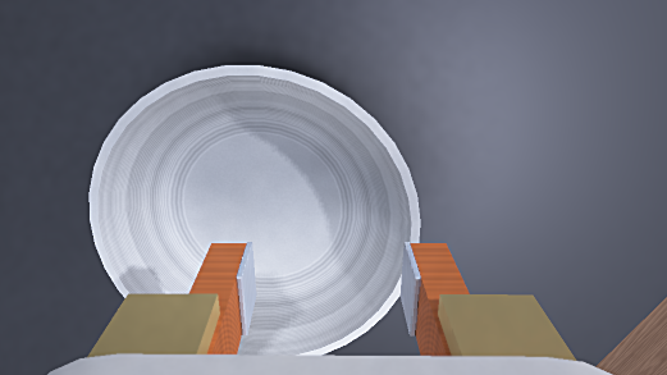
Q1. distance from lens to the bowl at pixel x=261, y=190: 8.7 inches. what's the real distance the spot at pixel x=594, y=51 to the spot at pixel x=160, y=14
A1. 7.4 inches

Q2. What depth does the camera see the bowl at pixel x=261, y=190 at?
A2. 8.7 inches

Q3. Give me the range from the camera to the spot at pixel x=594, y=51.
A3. 7.9 inches

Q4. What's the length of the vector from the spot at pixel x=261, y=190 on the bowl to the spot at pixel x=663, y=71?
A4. 7.3 inches

